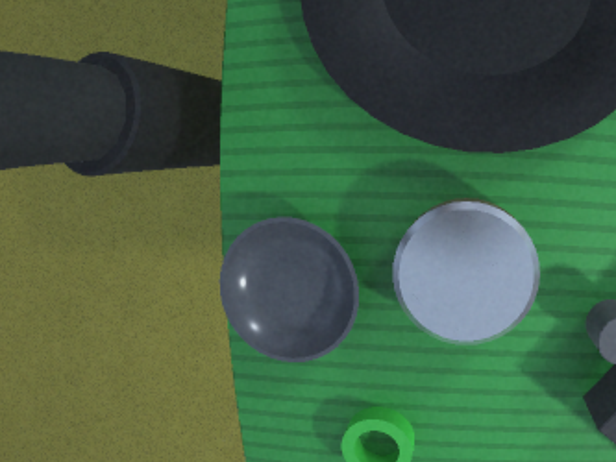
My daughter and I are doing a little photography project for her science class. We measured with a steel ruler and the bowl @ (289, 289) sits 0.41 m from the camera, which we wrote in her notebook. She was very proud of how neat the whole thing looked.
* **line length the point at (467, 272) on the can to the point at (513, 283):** 0.032 m.
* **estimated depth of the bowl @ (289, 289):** 0.41 m.
